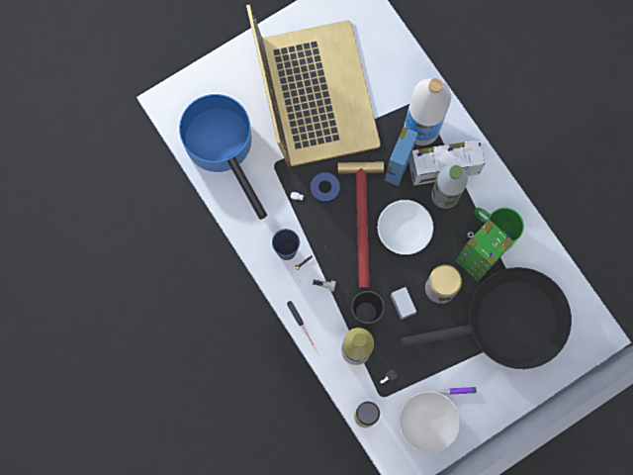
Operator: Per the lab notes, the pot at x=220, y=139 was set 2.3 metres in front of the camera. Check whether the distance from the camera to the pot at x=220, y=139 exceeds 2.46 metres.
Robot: nope
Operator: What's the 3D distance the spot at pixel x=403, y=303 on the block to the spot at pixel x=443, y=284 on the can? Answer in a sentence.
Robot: I get 0.1 metres.
